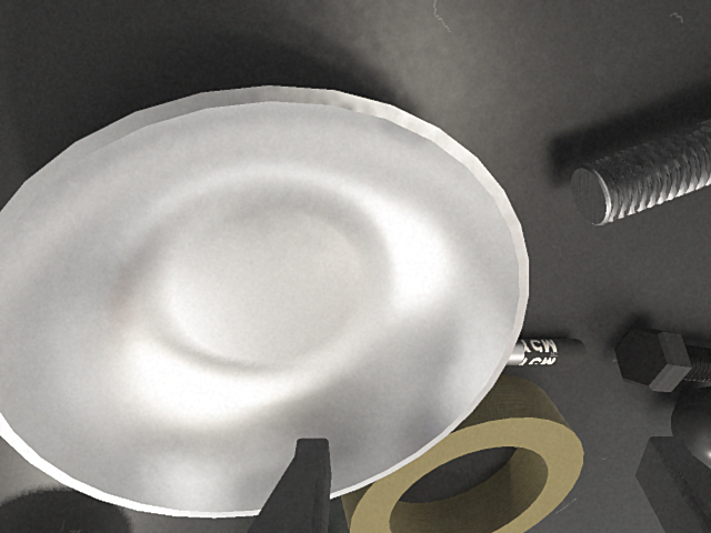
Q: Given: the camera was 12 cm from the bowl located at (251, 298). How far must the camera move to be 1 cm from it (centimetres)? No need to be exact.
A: 11 cm
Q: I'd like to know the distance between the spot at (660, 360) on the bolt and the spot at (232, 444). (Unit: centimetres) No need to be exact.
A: 13 cm
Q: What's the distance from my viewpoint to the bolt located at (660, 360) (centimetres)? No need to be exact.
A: 15 cm
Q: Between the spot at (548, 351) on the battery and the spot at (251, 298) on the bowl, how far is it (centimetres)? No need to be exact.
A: 9 cm
